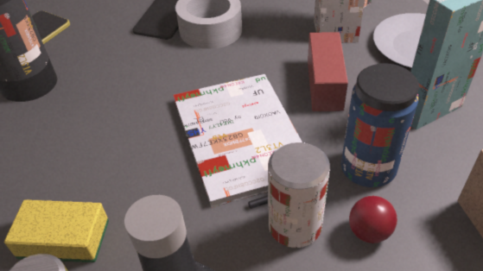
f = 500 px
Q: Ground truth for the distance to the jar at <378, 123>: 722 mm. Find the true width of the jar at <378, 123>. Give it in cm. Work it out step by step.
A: Depth = 72.2 cm (from the question)
Edges: (348, 117), (408, 132)
Apparent size = sqrt((408 - 348)**2 + (132 - 117)**2) = 62 px
Actual size = depth * apparent size / focal length = 72.2 * 62 / 500 = 9.0 cm
